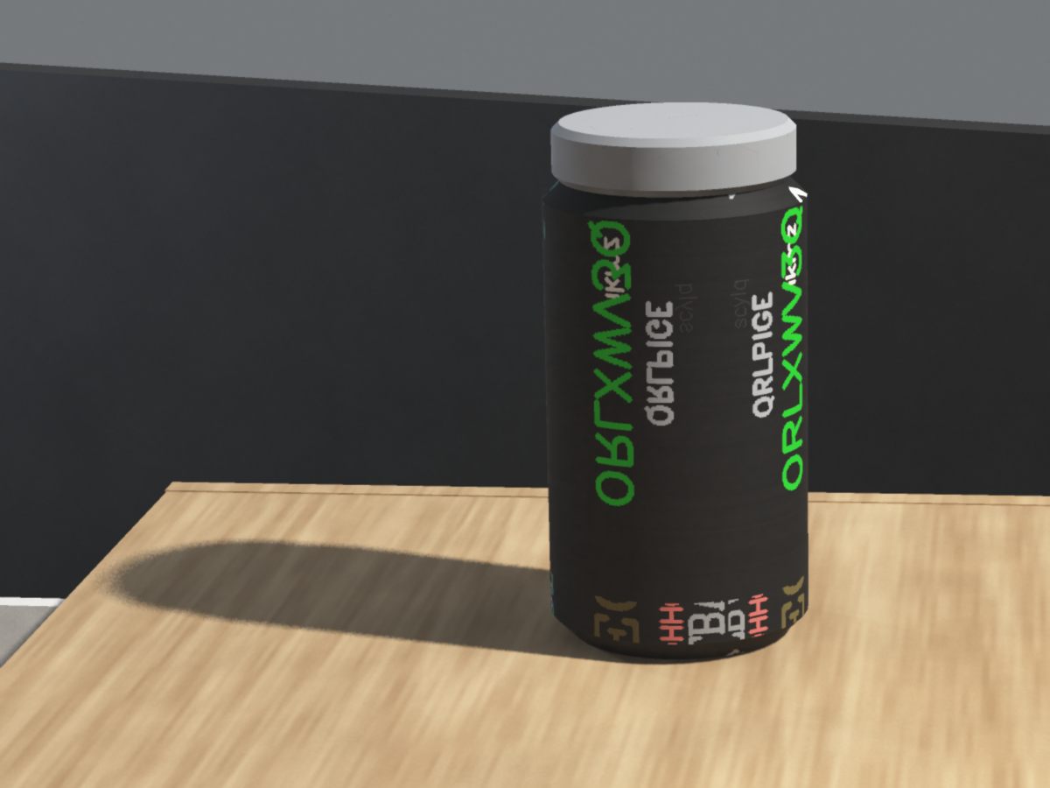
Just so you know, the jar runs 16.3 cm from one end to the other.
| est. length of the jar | 16.3 cm |
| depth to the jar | 93.7 cm |
